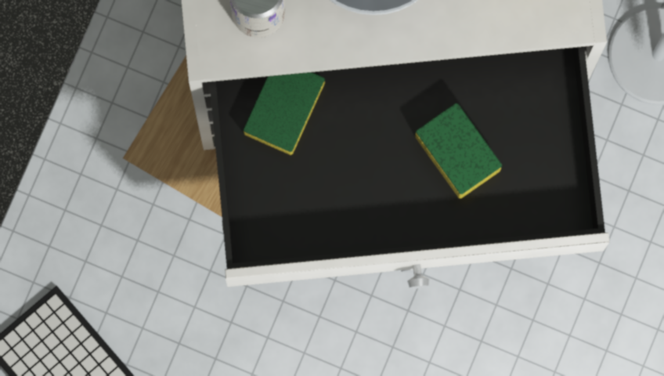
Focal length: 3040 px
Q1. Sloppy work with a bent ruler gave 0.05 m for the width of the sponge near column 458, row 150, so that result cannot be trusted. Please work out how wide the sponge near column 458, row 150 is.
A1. 0.07 m.

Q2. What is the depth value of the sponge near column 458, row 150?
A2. 3.77 m.

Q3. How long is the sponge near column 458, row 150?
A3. 0.1 m.

